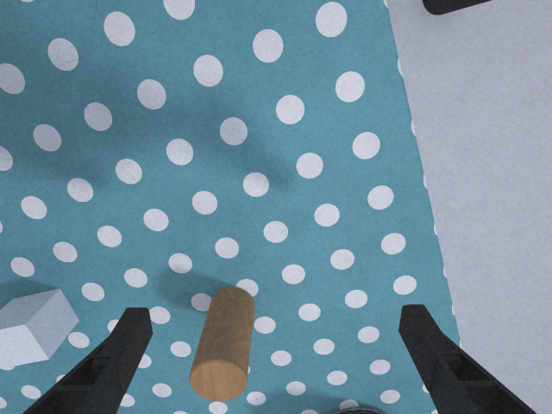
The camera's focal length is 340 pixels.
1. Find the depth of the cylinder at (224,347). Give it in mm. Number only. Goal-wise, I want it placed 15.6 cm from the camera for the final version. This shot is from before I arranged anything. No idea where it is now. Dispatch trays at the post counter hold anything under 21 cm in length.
195
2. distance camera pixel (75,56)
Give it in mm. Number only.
189
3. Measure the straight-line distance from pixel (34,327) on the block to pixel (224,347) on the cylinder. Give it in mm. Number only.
129
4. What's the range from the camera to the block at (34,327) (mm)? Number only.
222
